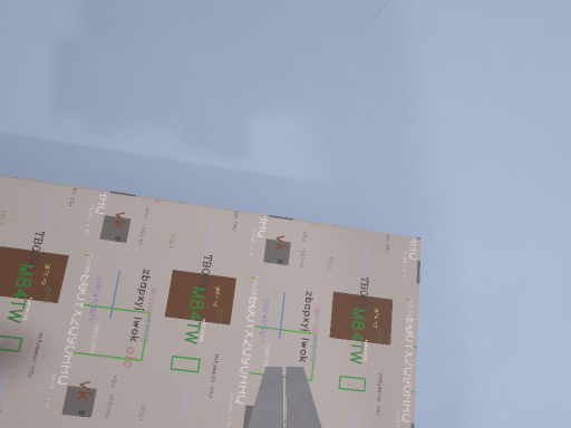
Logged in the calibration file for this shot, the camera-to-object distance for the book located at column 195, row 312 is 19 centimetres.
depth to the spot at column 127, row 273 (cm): 19
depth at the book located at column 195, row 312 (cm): 19
